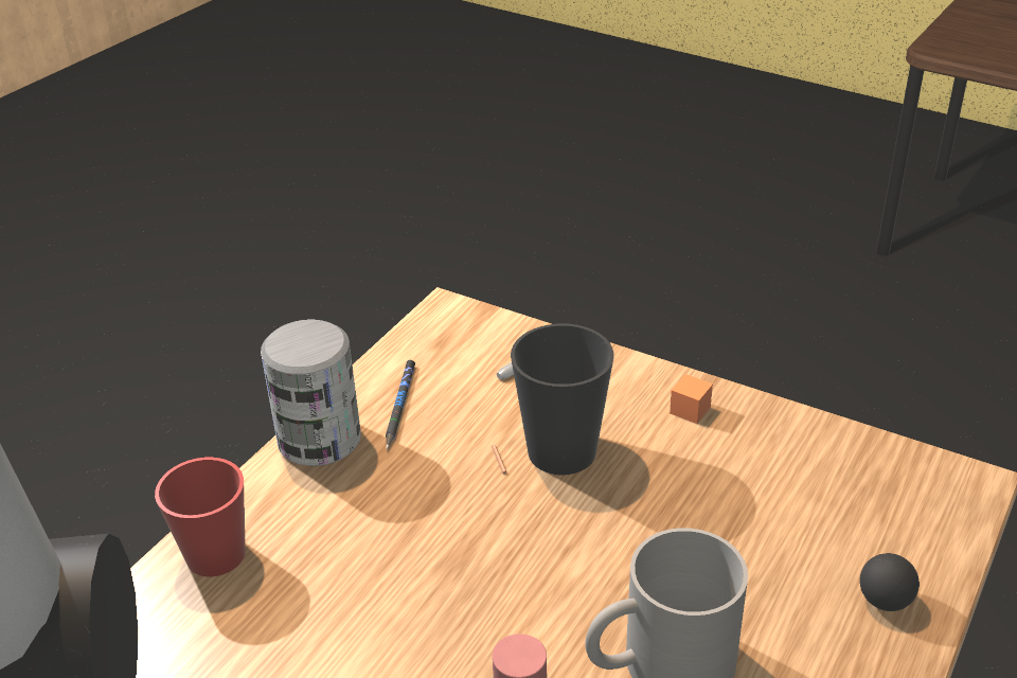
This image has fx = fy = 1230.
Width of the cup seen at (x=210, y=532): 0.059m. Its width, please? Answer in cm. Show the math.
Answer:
Physical span ≈ 5.9 cm, as given
Answer: 5.9 cm
